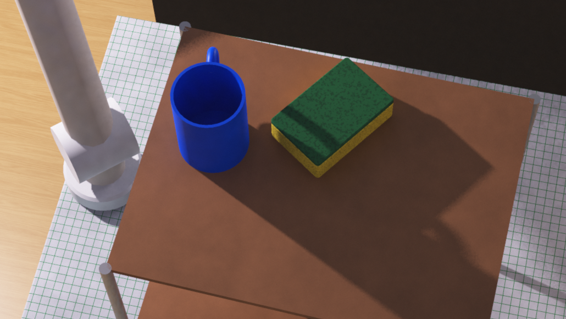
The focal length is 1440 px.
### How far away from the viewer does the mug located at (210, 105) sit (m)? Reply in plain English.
The camera is separated from the mug located at (210, 105) by 1.47 meters.

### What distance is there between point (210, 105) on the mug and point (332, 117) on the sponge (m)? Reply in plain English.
Measured in 3D, the distance from point (210, 105) on the mug to point (332, 117) on the sponge is 0.13 meters.

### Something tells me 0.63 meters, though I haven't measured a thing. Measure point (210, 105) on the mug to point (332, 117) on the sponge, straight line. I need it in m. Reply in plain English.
The direct distance between point (210, 105) on the mug and point (332, 117) on the sponge works out to 0.13 meters.

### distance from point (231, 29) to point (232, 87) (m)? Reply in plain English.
Taking depth into account, point (231, 29) and point (232, 87) are 0.93 meters apart.

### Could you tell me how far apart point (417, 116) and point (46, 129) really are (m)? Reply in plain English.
The 3D distance between point (417, 116) and point (46, 129) comes to 1.37 meters.

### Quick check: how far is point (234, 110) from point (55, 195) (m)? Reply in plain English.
Measured point to point, point (234, 110) and point (55, 195) are 1.25 meters apart.

